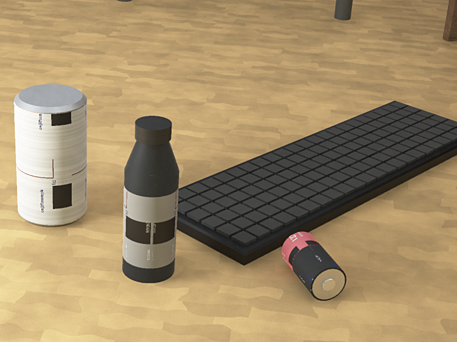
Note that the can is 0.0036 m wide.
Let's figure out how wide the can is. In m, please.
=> About 0.064 m, going by the photo. Is 0.0036 m a typo?
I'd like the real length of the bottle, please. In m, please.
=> Estimated 0.145 m.
